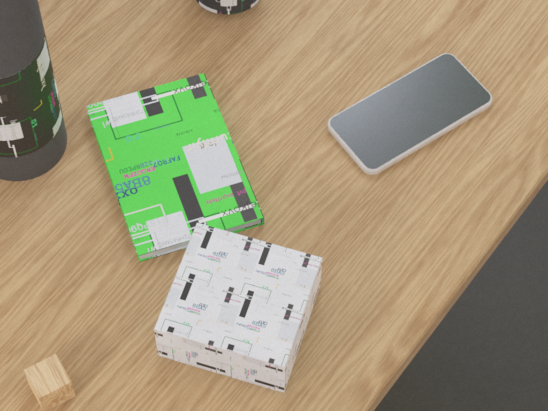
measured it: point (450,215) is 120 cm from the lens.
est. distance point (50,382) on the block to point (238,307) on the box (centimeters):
17
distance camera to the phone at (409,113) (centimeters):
125
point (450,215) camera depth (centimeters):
120
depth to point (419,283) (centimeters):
116
